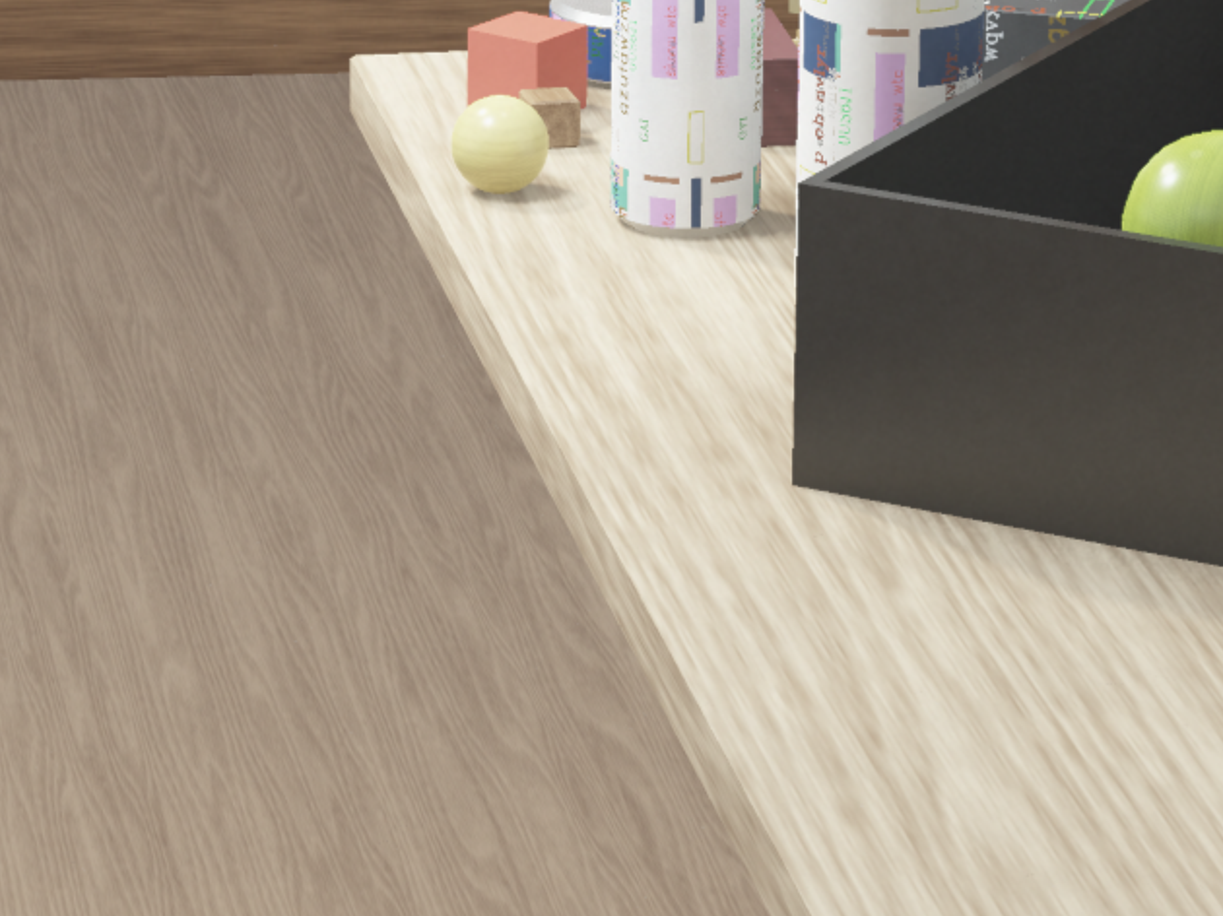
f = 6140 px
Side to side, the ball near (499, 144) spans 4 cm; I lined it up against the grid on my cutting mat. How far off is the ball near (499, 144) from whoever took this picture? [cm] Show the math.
True size: about 4.0 cm (from the question)
Edge pixels: (465, 110), (533, 177)
Apparent size = sqrt((533 - 465)^2 + (177 - 110)^2) = 95 px
Distance from the camera = focal length * true size / apparent size = 6140 * 4.0 / 95 = 258.5 cm
